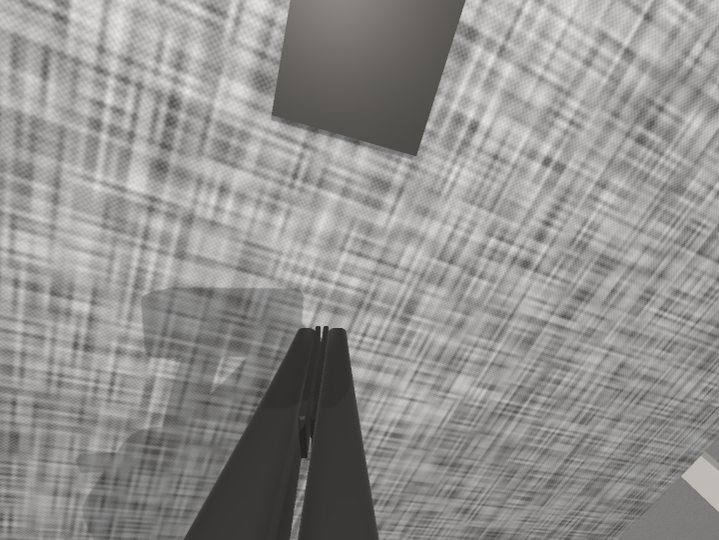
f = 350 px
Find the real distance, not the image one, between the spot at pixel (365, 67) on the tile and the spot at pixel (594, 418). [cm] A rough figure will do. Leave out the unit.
34

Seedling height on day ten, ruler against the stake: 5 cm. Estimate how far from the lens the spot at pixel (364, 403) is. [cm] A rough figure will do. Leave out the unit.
26

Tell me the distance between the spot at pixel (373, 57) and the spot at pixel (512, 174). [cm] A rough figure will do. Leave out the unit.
10

